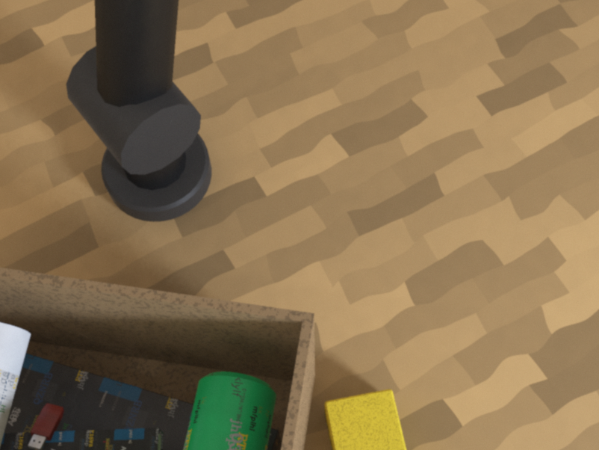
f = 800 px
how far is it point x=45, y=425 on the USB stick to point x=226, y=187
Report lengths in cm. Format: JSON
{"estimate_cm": 38.1}

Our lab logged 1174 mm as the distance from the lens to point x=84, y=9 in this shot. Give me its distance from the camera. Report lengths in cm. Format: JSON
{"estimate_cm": 117.4}

